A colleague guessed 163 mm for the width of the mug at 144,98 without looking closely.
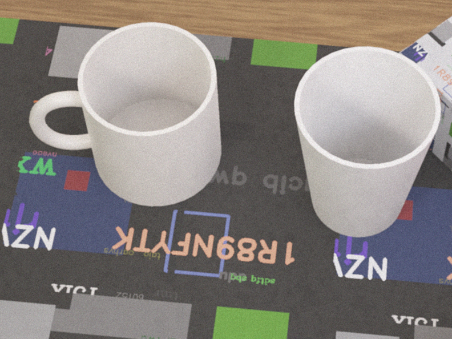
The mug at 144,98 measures 122 mm across.
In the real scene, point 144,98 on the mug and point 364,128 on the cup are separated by 162 mm, point to point.
